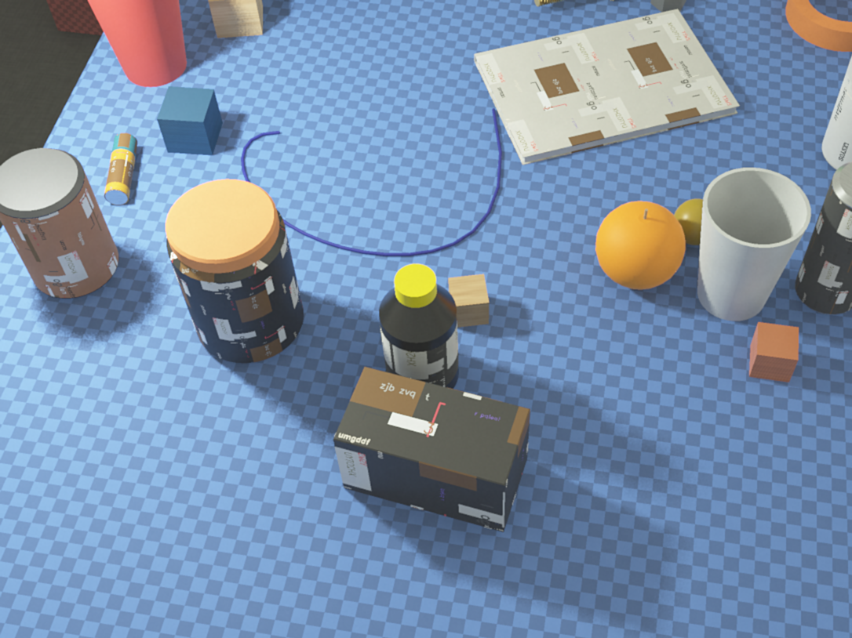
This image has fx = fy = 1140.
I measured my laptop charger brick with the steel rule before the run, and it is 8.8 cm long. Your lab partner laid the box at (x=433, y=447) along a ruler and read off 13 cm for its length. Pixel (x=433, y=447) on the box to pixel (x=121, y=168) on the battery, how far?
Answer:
about 41.2 cm
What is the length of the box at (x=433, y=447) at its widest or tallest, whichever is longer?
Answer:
13 cm
